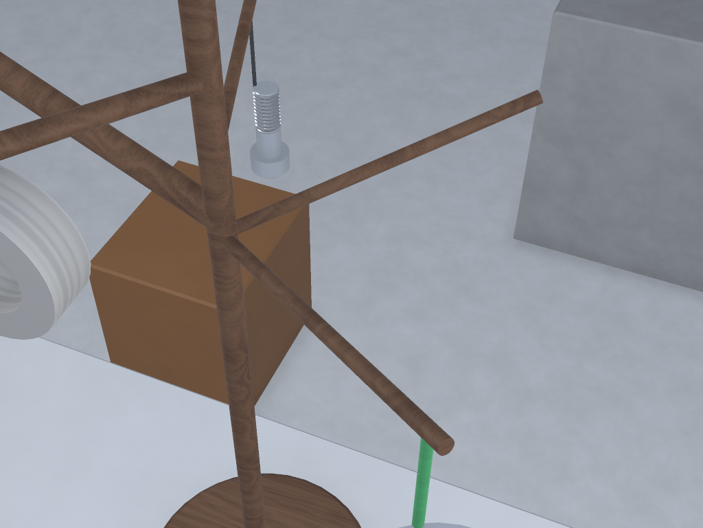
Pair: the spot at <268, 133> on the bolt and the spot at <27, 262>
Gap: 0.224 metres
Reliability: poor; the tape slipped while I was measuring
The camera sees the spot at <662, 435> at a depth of 1.699 metres.
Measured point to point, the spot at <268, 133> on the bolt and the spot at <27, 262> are 0.194 metres apart.
